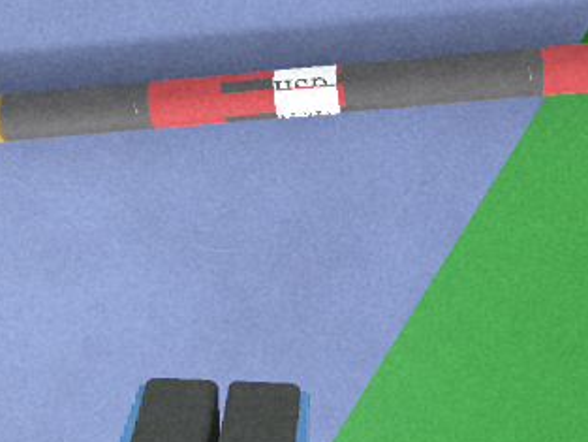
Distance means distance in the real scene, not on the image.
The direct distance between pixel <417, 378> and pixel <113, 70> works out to 94mm.
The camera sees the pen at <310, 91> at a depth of 217mm.
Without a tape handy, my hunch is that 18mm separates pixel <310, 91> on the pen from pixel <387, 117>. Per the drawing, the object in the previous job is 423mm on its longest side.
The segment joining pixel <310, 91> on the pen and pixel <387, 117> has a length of 19mm.
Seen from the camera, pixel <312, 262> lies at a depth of 248mm.
